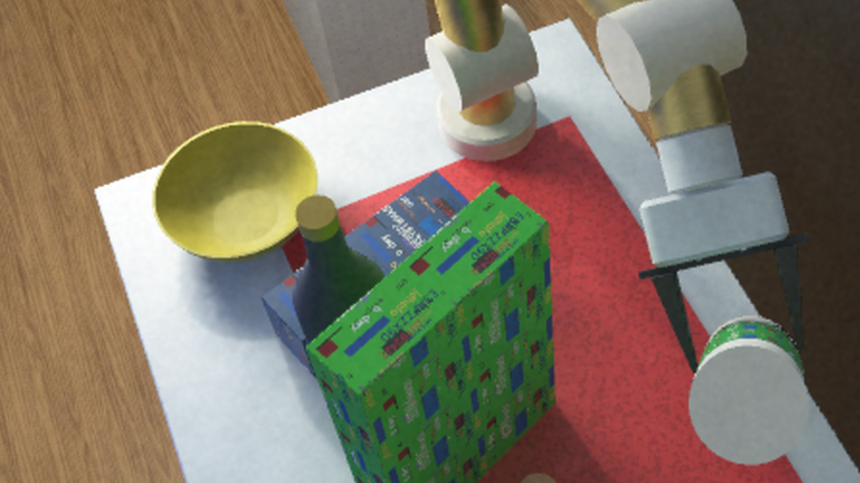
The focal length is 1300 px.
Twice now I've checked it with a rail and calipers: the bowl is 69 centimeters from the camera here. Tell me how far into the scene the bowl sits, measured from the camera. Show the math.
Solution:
Distance from the camera ≈ 69.0 cm (given)
There's nothing to calculate: the depth is 69.0 cm.
